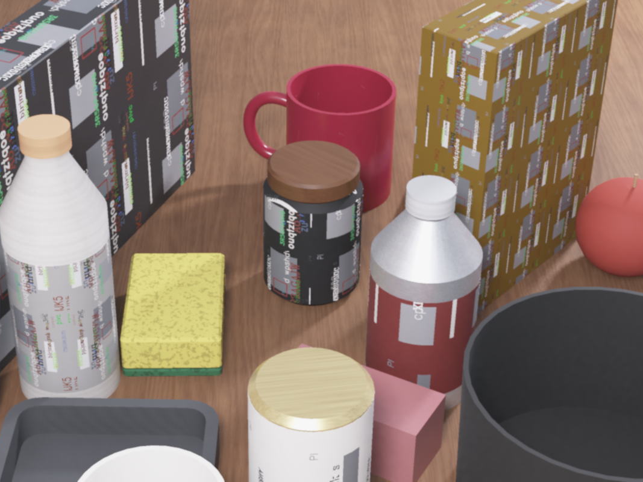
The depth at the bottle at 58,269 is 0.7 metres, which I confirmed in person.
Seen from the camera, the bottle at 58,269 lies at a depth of 0.7 metres.
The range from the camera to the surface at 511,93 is 0.759 metres.
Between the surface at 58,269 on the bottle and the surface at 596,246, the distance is 0.339 metres.
